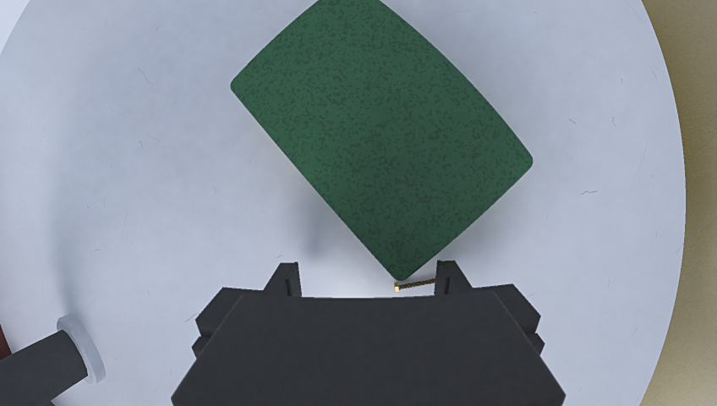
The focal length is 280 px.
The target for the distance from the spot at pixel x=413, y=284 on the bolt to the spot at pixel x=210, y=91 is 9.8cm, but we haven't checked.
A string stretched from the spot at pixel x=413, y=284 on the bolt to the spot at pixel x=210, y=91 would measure 15cm.
